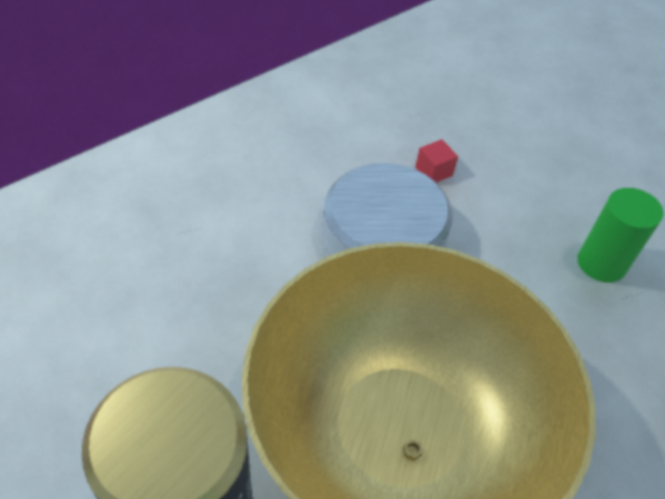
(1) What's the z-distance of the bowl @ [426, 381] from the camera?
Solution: 43.4 centimeters.
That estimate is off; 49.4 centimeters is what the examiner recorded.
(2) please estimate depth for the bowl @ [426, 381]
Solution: 49.4 centimeters.
